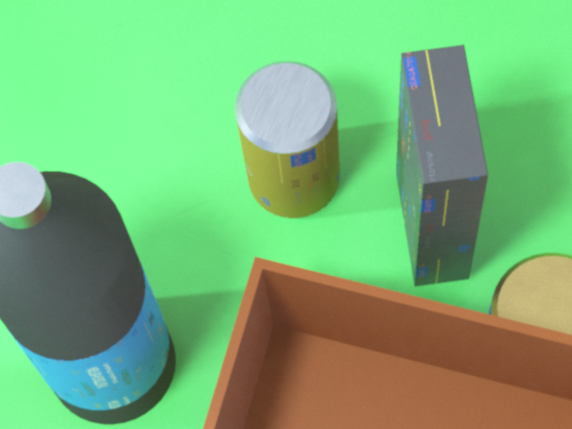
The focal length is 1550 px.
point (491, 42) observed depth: 1152 mm.
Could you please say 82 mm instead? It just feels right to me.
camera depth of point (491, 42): 1152 mm.
